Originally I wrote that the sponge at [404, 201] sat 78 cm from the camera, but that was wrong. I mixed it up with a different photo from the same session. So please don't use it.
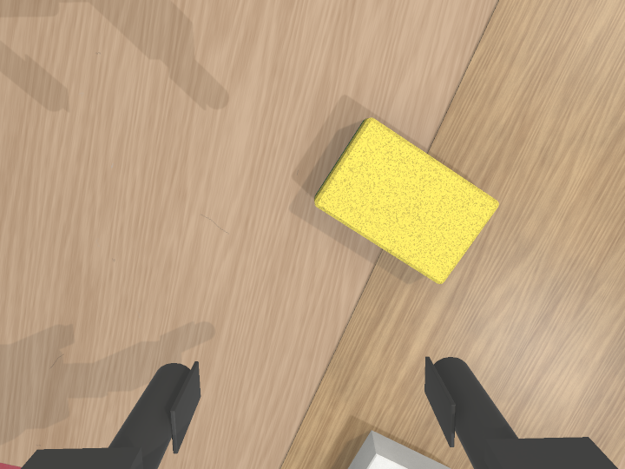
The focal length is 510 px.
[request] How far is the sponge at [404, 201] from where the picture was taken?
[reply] 29.2 cm
